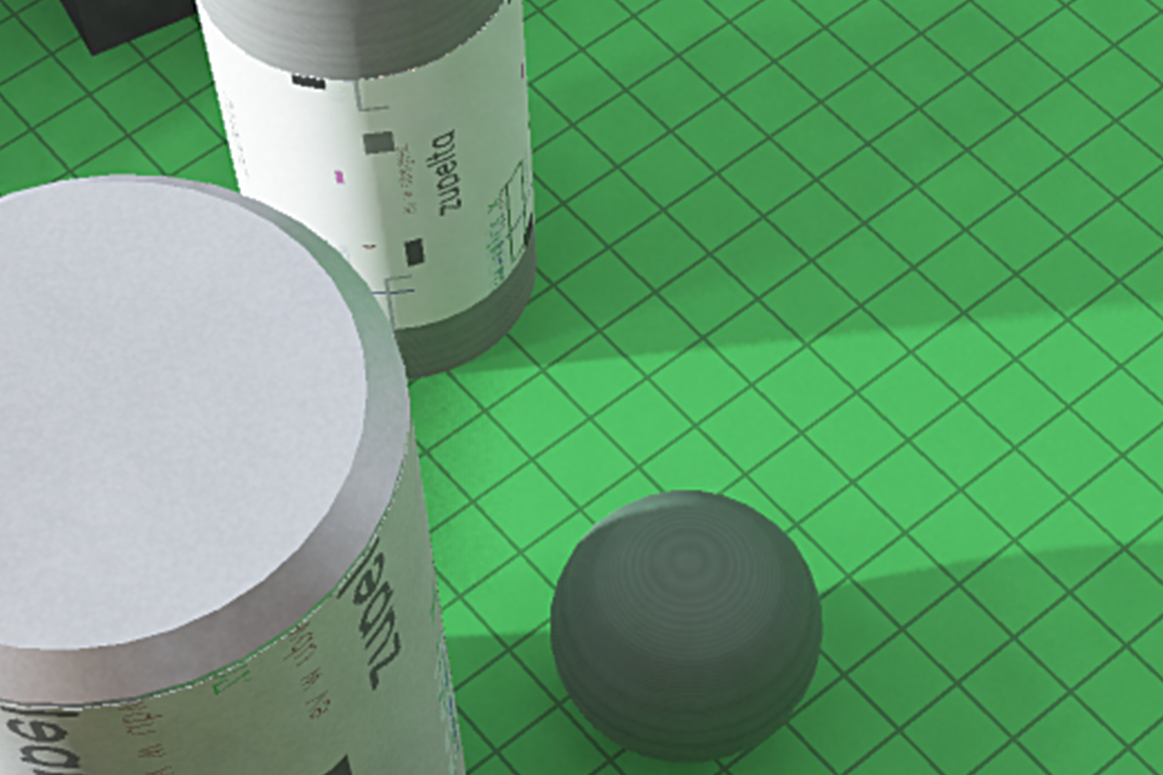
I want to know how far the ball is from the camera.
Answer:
33.5 centimeters.
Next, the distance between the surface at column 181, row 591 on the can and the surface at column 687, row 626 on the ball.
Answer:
10.7 centimeters.
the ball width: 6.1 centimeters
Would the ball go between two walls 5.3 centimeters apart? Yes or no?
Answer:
No.
